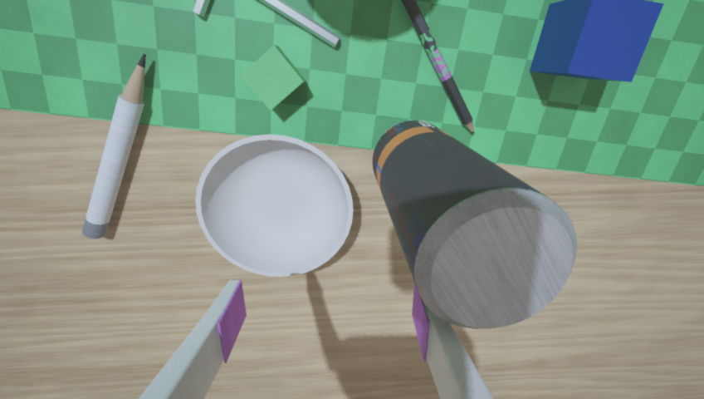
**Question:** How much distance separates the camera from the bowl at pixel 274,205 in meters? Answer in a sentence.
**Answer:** Relative to the camera, the bowl at pixel 274,205 sits at a depth of 0.233 m.

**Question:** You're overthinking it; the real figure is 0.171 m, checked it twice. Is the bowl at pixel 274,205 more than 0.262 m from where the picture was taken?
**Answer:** No.

